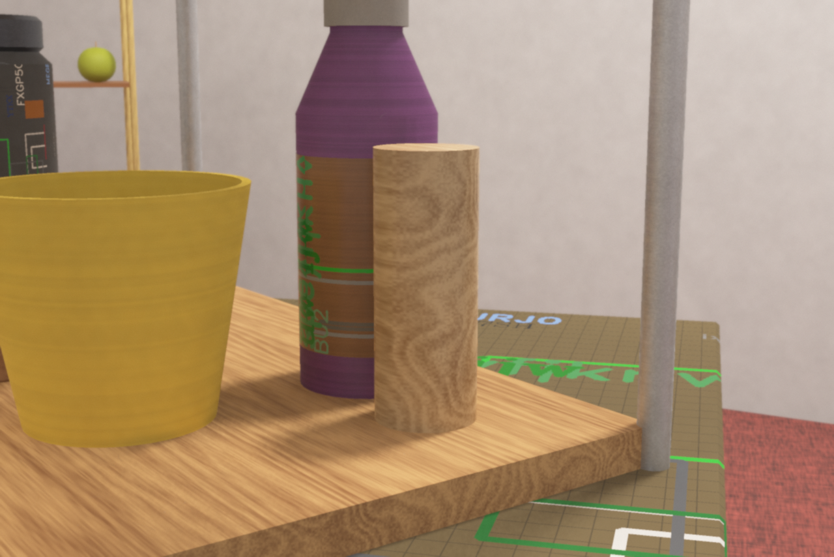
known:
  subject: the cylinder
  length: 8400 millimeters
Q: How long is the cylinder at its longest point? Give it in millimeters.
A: I think there's been a mix-up: it looks like 92 millimeters, not 8400 millimeters.
